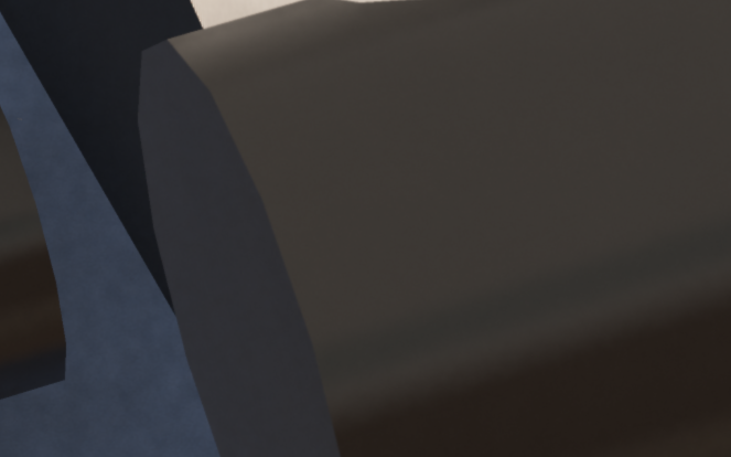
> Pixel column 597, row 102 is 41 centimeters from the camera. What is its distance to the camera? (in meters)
Based on your figure, 0.41 metres.
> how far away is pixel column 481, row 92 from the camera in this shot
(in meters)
It's 0.411 metres away.
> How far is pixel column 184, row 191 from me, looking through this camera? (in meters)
That's 0.433 metres.
